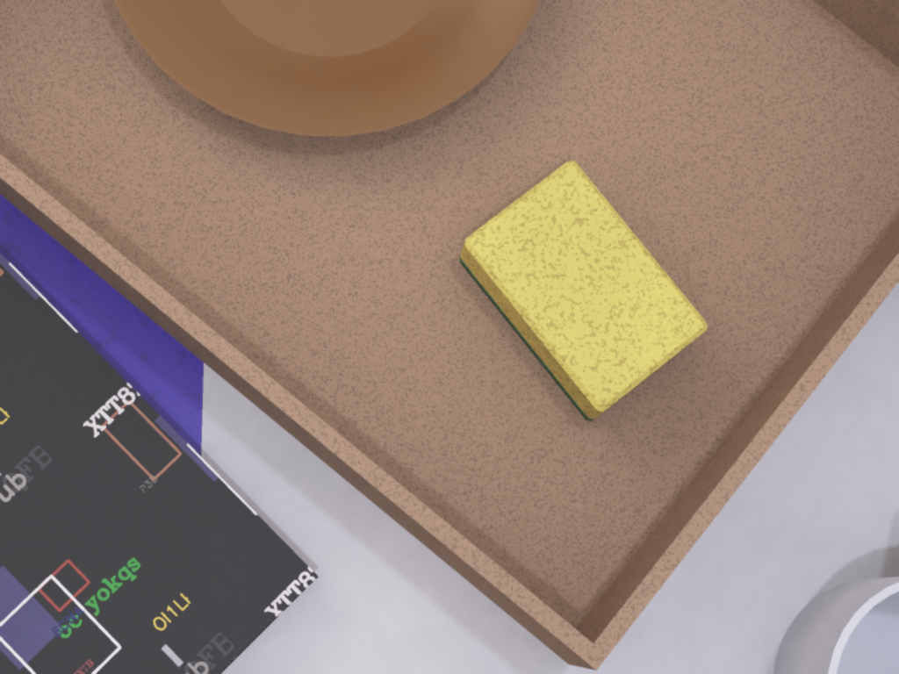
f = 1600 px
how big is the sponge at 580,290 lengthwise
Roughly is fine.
3 inches.

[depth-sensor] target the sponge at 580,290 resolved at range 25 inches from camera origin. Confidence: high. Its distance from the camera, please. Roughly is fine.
25 inches.

